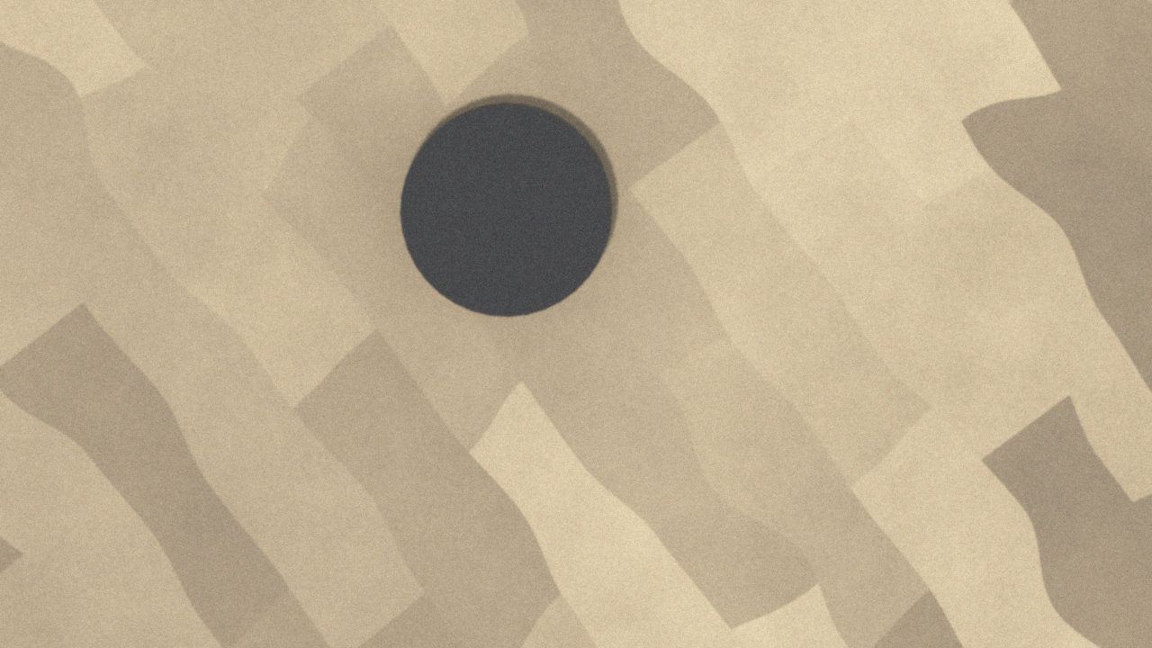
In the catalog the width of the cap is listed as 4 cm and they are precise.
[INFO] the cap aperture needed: 4 cm
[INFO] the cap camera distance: 93 cm
